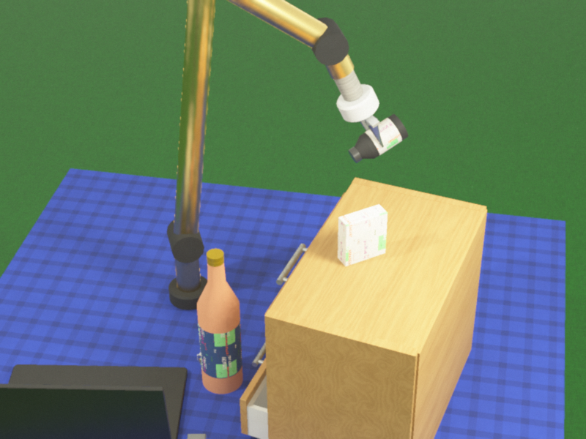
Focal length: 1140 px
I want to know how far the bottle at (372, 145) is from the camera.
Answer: 2.2 meters
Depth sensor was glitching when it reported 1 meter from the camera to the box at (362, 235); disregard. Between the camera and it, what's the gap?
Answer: 1.87 meters
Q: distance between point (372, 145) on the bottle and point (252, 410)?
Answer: 0.57 meters
